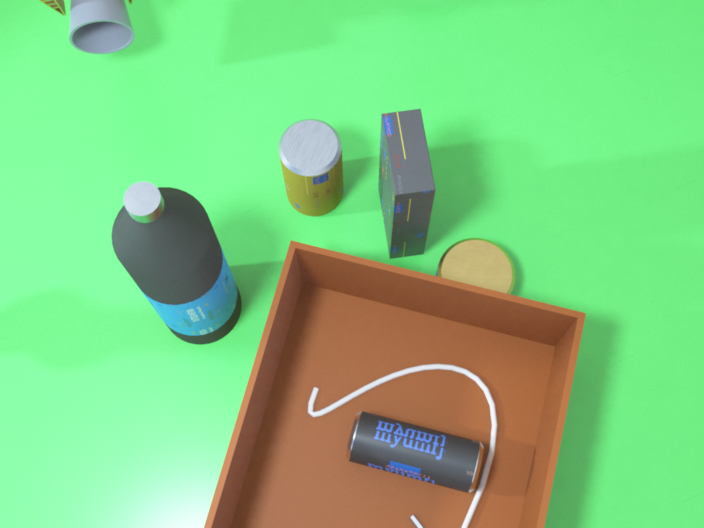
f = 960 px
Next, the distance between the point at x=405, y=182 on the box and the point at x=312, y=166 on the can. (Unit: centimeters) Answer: 12.2
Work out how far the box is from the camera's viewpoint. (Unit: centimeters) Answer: 91.5
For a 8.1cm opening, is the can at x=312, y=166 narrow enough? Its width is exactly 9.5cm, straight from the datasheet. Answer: No.
